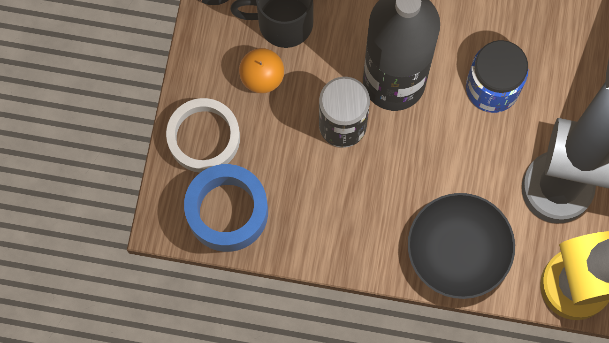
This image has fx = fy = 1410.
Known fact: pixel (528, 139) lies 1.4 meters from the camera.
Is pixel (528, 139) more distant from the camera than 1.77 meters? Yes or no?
no

